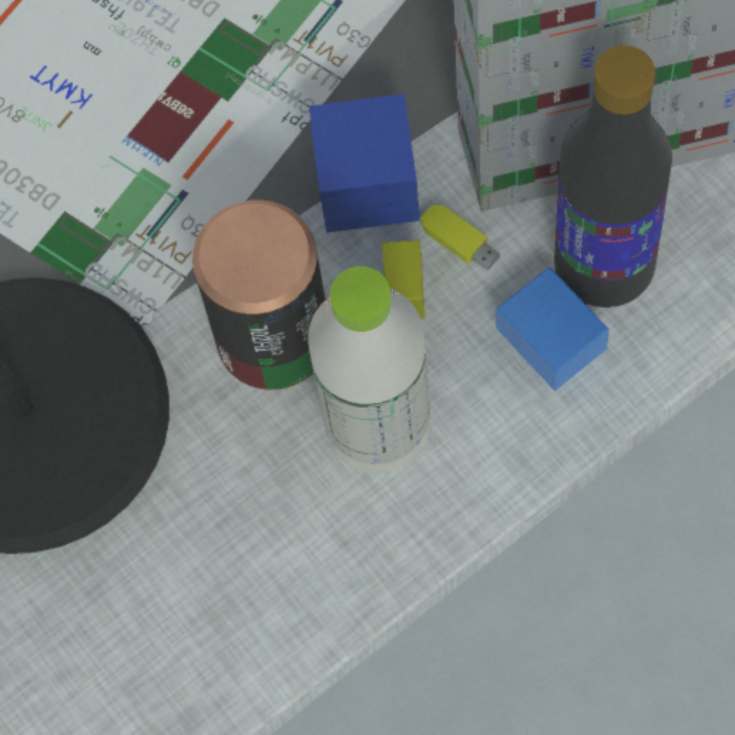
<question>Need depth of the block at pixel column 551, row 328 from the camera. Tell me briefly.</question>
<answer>It's 1.32 meters away.</answer>
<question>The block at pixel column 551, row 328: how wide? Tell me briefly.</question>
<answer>Approximately 0.06 meters.</answer>
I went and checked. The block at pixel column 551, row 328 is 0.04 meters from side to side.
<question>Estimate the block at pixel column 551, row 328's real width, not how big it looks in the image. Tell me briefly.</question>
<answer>From what you told me, 0.04 meters.</answer>
